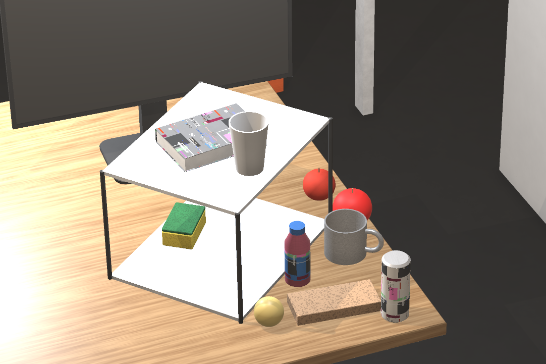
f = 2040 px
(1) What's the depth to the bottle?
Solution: Approximately 3.86 m
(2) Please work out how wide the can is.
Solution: Approximately 0.05 m
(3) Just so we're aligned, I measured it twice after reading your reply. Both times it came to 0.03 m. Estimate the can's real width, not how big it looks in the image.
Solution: 0.03 m
